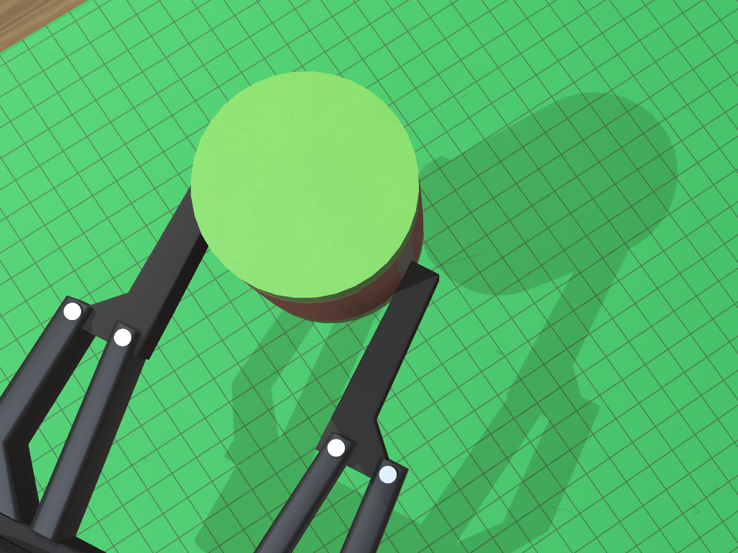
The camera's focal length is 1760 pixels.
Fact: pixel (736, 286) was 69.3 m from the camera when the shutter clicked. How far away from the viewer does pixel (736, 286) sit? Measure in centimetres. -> 69.3 m can't be right. It looks like about 69.3 cm.
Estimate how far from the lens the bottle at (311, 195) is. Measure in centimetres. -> 40.4 cm
